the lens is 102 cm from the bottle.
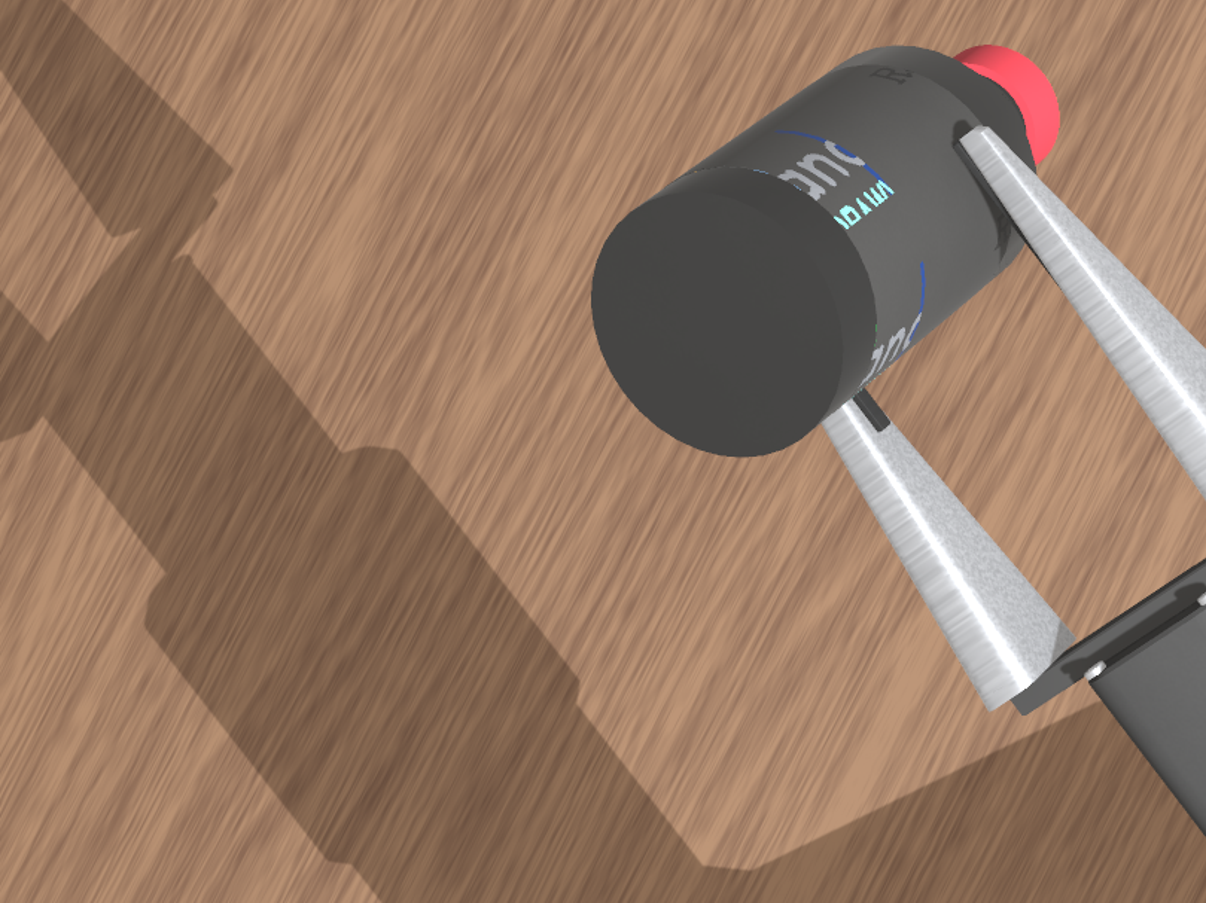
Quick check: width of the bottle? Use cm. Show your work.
Distance from the camera ≈ 102.0 cm (from the question)
Opposite edges: (748, 129), (920, 339)
Size in the image = √((920 - 748)² + (339 - 129)²) = 271 px
Focal length ≈ 5030 px
Physical size = distance from the camera × size in the image / focal length = 102.0 × 271 / 5030 = 5.5 cm
